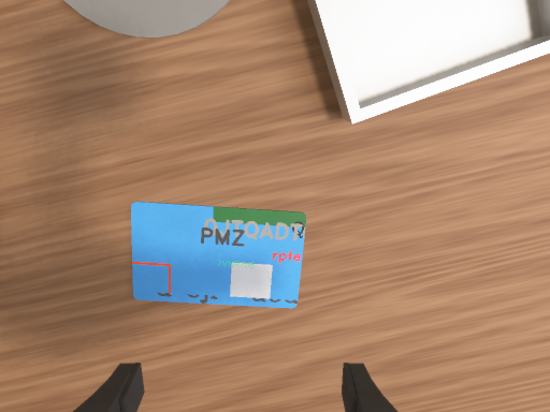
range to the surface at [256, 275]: 0.216 m
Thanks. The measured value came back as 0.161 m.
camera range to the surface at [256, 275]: 0.161 m
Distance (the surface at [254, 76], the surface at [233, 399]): 0.133 m
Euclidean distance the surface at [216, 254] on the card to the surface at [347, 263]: 0.05 m
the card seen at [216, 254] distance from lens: 0.158 m
